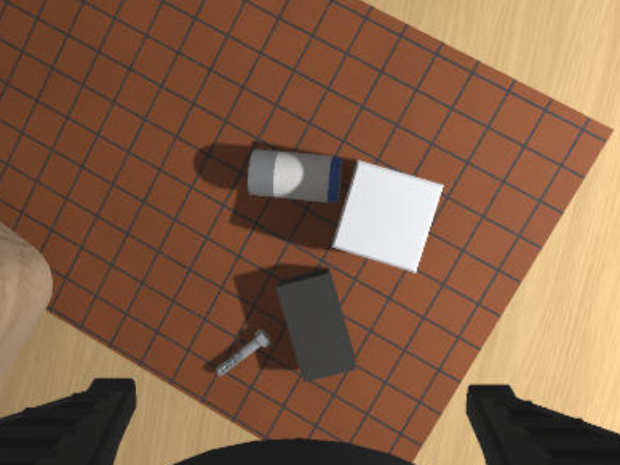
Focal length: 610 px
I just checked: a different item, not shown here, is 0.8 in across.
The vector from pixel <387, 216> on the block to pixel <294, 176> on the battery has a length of 2.2 in.
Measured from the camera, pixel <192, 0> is 13.7 in away.
